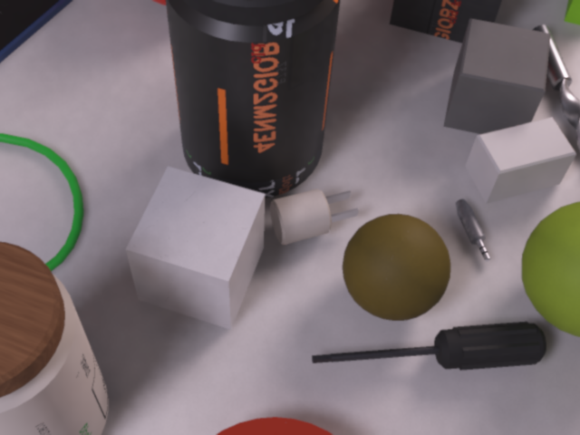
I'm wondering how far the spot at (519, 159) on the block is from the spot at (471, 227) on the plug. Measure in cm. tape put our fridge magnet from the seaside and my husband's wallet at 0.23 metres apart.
4.7 cm
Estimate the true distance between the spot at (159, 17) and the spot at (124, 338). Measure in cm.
24.7 cm
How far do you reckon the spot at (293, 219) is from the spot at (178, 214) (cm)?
7 cm
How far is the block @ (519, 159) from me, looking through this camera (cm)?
46.9 cm
